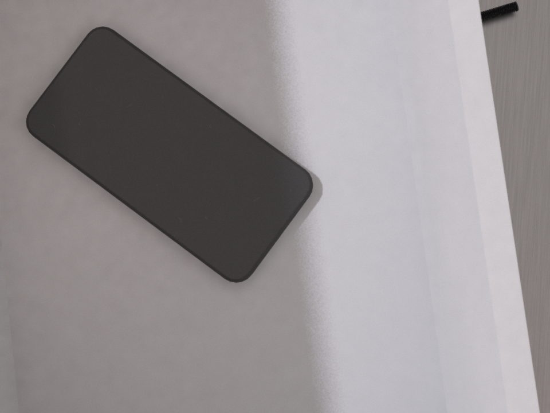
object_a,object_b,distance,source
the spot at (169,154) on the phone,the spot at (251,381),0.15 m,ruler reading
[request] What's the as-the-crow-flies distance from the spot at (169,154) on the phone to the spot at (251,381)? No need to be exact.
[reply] 0.15 m
